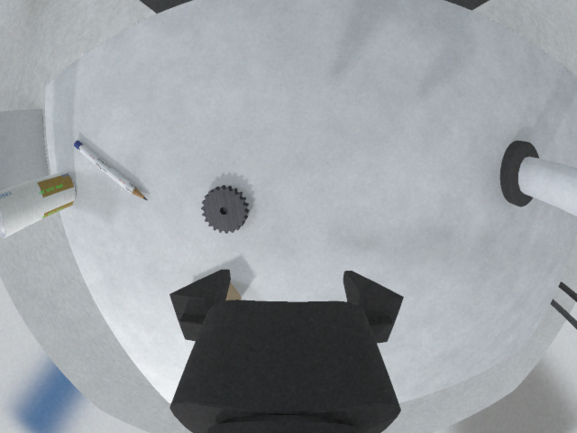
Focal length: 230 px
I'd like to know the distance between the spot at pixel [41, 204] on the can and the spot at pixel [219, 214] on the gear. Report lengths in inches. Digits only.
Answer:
9.5
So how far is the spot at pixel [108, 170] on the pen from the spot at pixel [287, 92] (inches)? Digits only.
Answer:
8.6
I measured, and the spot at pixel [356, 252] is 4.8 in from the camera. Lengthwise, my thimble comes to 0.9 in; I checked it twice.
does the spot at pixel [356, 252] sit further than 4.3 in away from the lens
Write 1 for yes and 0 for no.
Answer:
1
